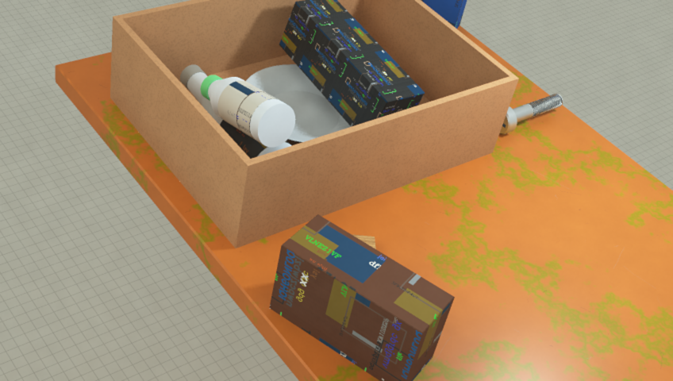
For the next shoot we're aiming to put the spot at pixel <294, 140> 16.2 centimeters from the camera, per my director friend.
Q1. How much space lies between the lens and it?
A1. About 124.6 centimeters.

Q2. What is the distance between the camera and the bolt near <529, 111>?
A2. About 134.8 centimeters.

